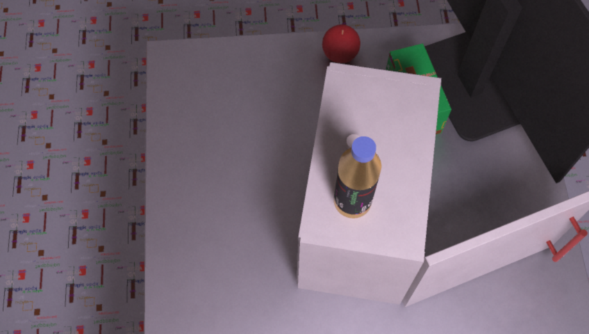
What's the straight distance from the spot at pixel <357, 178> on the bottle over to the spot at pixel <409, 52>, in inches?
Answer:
19.1
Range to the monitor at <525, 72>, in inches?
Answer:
49.1
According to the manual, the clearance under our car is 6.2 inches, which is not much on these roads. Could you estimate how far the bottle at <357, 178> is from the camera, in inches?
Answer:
37.5
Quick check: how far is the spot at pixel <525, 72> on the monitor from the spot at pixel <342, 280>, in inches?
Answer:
18.2
